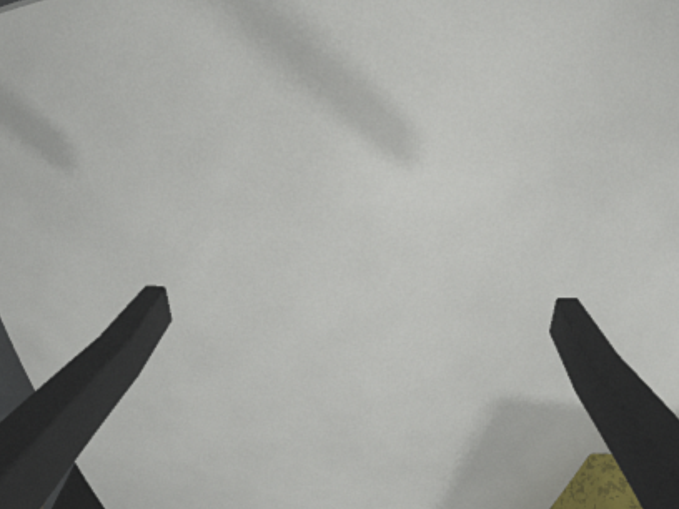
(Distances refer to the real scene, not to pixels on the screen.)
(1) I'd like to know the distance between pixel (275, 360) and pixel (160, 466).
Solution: 7.7 cm
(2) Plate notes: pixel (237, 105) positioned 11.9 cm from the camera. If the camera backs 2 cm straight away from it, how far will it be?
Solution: 13.9 cm
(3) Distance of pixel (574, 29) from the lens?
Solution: 10.5 cm
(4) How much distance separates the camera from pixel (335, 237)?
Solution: 13.3 cm
